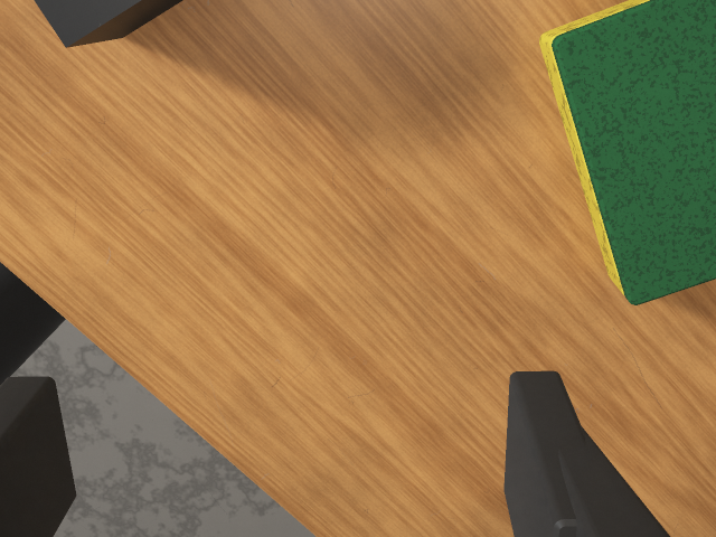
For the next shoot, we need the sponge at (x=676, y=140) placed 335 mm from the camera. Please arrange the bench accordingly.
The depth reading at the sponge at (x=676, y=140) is 244 mm.
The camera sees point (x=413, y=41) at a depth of 263 mm.
